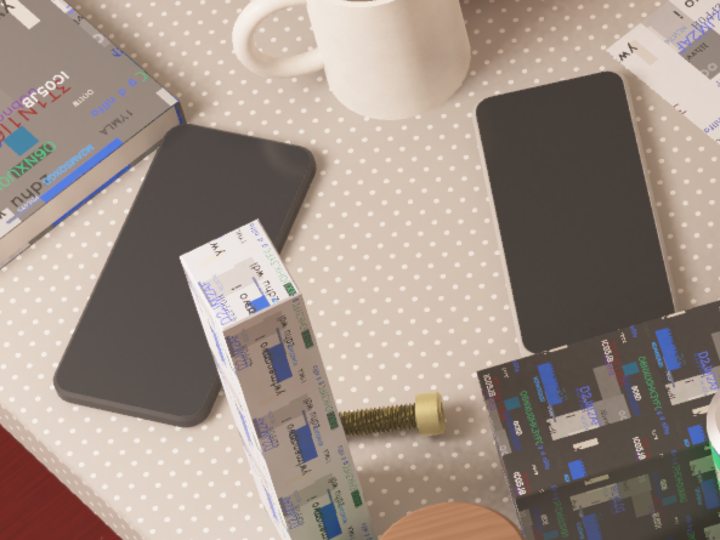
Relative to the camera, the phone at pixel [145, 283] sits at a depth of 247cm.
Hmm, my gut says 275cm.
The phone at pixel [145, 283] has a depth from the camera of 247cm.
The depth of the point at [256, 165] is 249cm.
